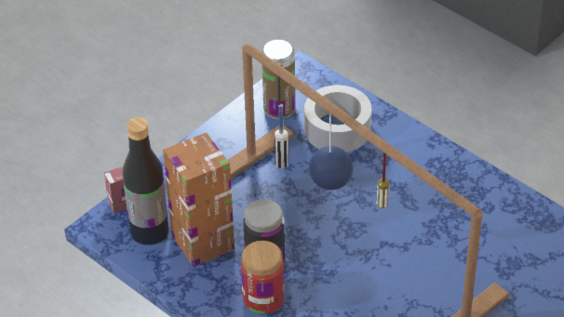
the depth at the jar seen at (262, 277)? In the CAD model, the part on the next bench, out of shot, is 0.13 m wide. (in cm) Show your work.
Actual size ≈ 5.9 cm
Edge pixels: (242, 278), (283, 276)
Size in pixels = √((283 - 242)² + (278 - 276)²) = 41 px
Focal length ≈ 1590 px
Depth = focal length × actual size / size in pixels = 1590 × 5.9 / 41 = 228.8 cm
